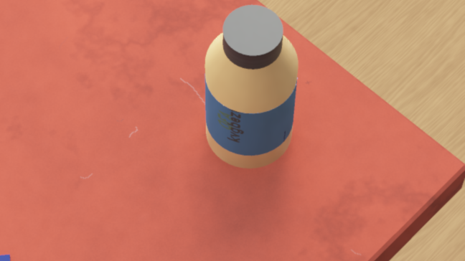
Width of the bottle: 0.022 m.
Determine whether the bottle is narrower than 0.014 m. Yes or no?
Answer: No.
